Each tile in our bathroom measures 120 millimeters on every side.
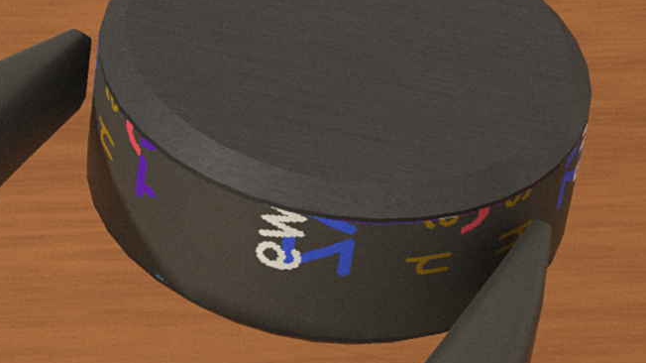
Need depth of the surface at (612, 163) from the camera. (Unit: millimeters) 770 millimeters
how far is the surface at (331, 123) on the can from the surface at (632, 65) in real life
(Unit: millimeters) 194 millimeters
